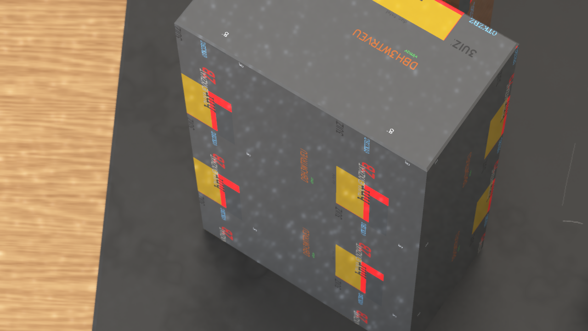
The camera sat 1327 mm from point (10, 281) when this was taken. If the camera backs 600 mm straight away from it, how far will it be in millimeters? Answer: 1927
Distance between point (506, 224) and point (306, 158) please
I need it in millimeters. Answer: 123
